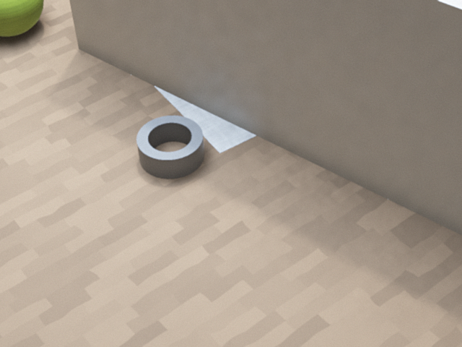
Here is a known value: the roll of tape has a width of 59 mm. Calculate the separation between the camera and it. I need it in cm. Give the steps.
Physical span = 5.9 cm, as given
Edge pixels: (139, 151), (203, 142)
Apparent span = sqrt((203 - 139)^2 + (151 - 142)^2) = 65 px
Focal length ≈ 910 px
Depth = focal length * physical span / apparent span = 910 * 5.9 / 65 = 82.6 cm
